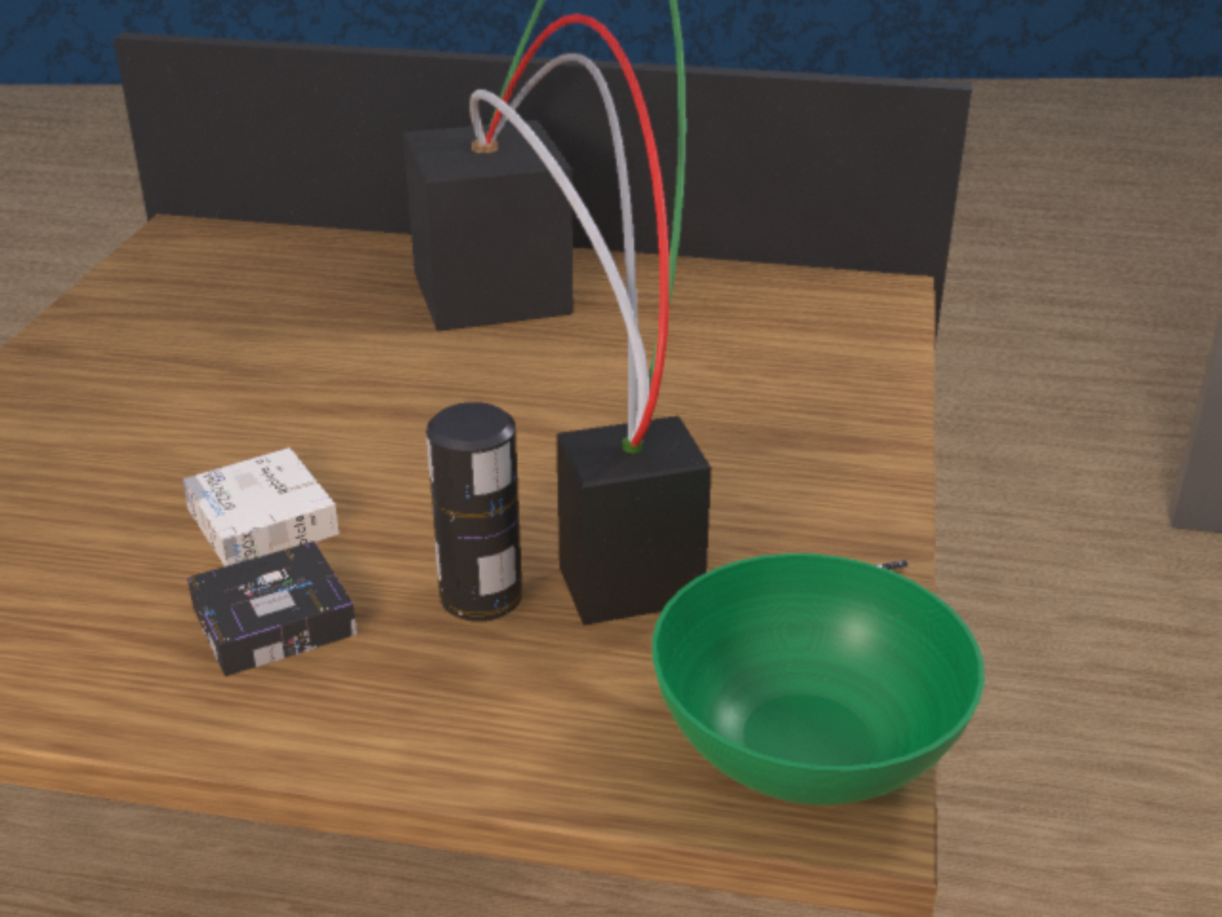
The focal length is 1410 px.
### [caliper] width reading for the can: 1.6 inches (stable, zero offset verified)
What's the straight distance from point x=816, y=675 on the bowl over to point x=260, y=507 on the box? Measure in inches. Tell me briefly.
Straight line: 12.3 inches.

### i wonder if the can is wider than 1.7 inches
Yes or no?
no

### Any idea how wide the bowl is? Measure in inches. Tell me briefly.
5.5 inches

